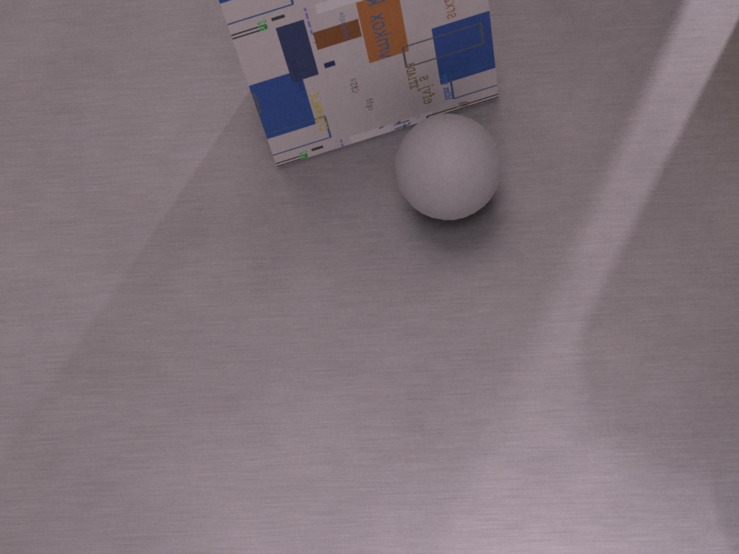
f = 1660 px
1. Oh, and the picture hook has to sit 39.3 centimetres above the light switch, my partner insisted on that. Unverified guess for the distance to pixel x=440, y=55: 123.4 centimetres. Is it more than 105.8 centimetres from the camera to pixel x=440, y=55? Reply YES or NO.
NO
